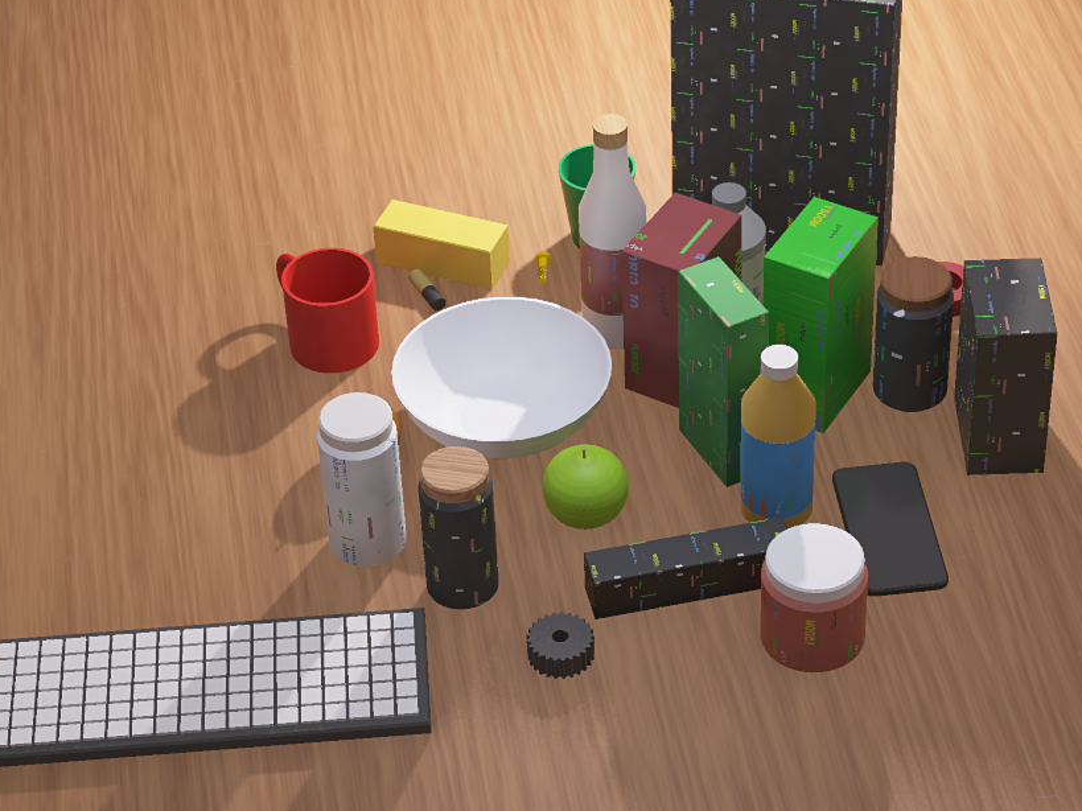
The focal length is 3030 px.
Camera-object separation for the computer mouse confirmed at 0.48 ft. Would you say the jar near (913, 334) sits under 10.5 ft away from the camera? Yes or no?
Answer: yes
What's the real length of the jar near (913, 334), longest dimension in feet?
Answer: 0.5 ft
